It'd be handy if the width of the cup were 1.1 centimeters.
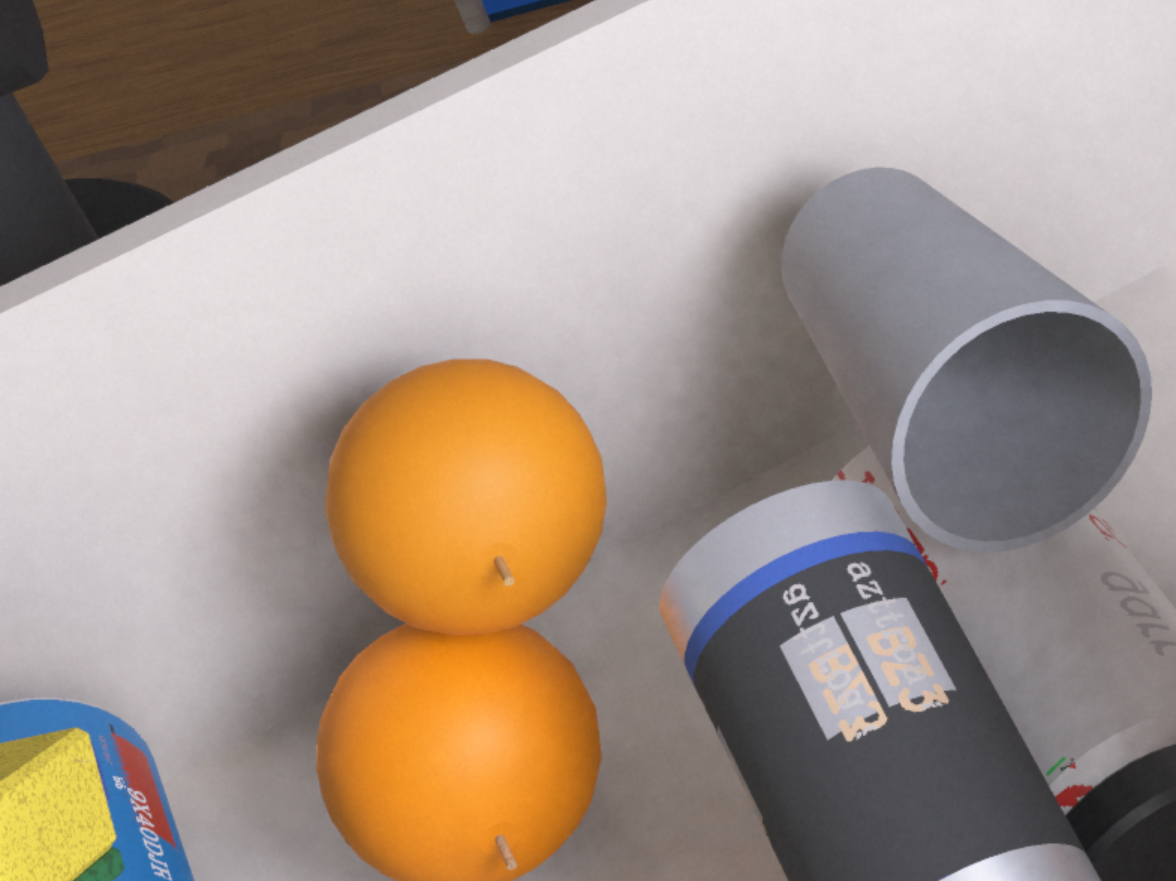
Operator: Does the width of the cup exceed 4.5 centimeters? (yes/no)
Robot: Yes.
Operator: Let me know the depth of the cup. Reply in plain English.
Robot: About 69.8 centimeters.
